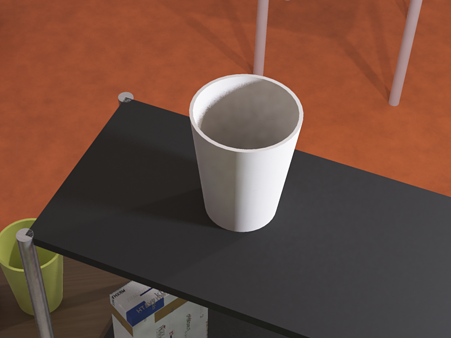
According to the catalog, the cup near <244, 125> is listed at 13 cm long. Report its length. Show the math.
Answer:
Physical span ≈ 13.0 cm (as stated)
Answer: 13.0 cm
